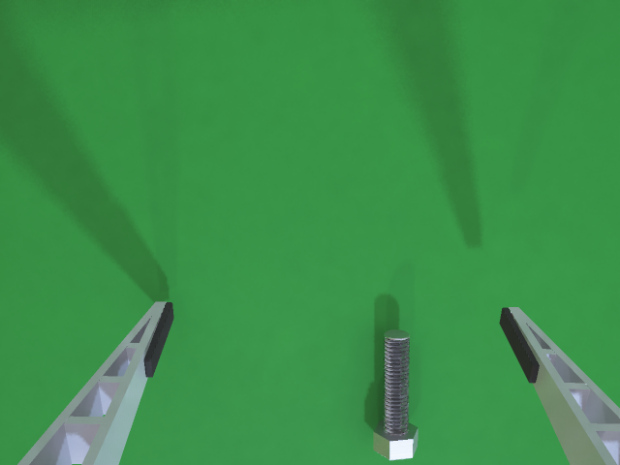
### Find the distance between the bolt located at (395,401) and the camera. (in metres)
0.186 m.

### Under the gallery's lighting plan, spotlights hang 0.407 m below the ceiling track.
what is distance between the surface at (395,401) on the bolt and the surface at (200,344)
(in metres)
0.062 m.

